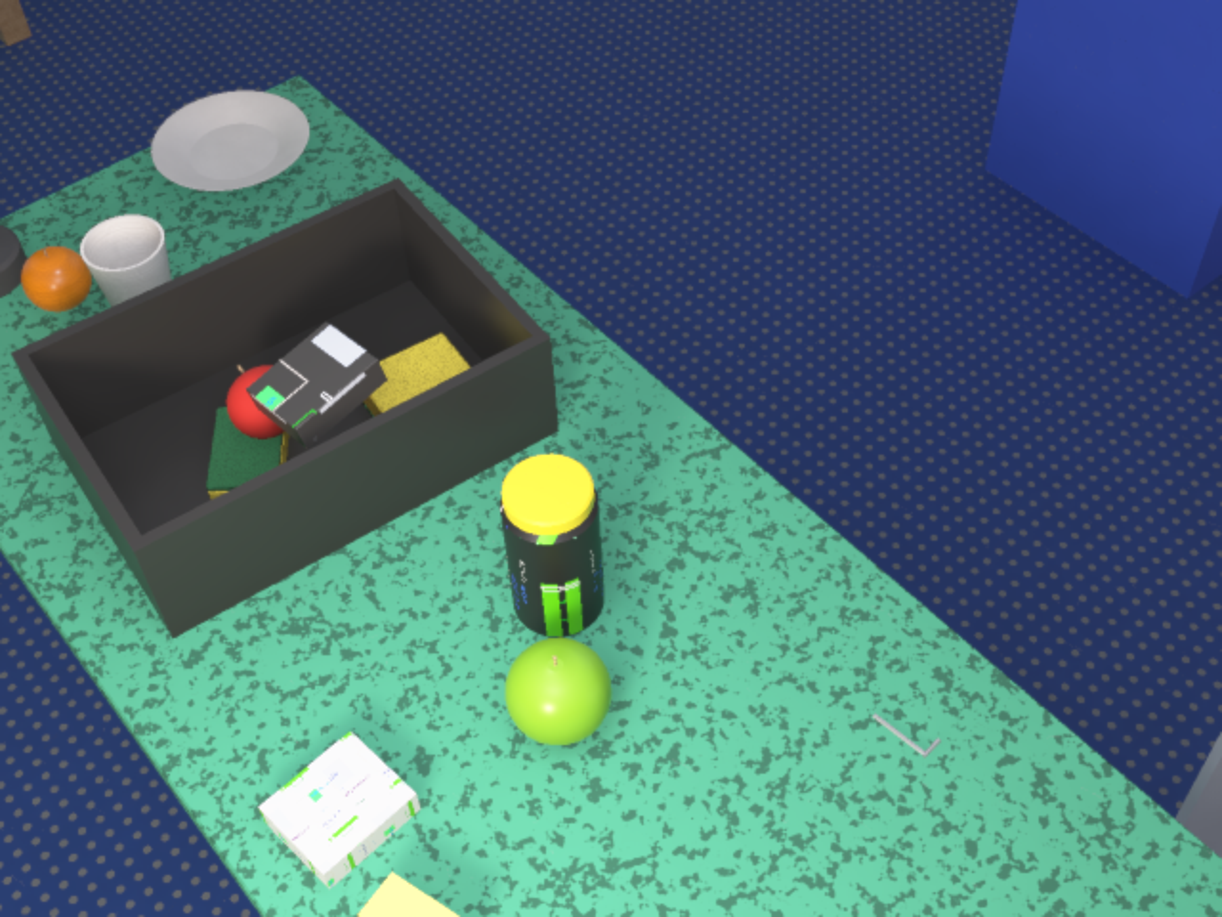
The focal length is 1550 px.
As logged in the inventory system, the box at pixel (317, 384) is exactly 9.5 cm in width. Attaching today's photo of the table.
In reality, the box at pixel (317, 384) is 9.5 cm wide.
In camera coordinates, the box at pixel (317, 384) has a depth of 128 cm.
